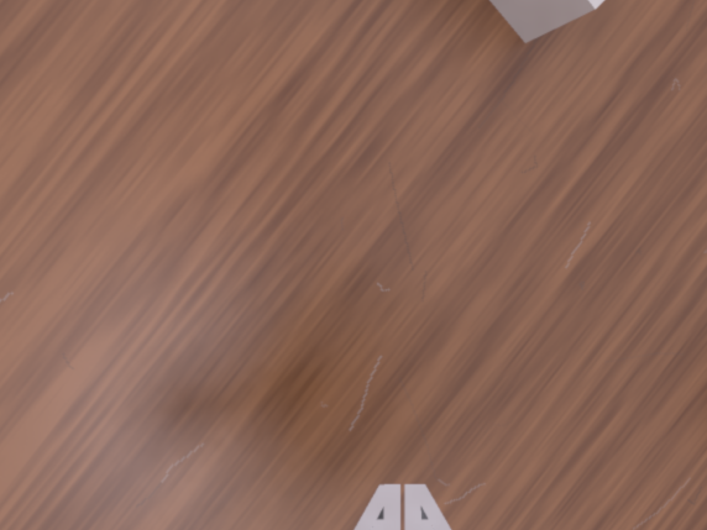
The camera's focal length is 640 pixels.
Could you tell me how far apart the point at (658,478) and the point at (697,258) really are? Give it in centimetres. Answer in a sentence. In the real scene, the point at (658,478) and the point at (697,258) are separated by 7cm, point to point.
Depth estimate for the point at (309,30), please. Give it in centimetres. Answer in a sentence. Along the camera's viewing axis, the point at (309,30) is 16.1cm out.
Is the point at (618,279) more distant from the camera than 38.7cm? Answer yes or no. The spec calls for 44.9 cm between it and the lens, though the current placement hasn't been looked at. No
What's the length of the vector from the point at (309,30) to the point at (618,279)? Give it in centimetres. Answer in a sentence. The 3D distance between the point at (309,30) and the point at (618,279) comes to 11cm.
